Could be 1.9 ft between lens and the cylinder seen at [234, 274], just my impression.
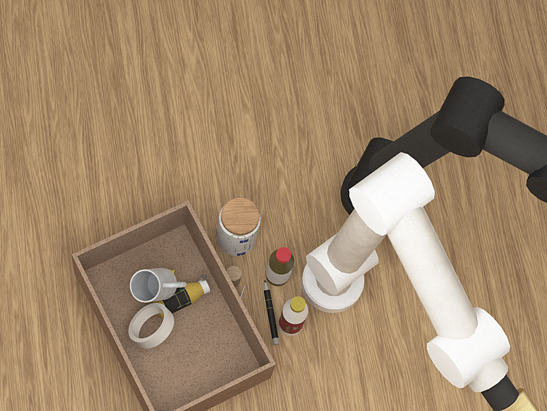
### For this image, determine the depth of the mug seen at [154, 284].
9.7 ft

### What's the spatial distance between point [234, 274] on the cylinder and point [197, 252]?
0.4 ft

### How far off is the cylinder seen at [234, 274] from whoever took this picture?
9.8 ft

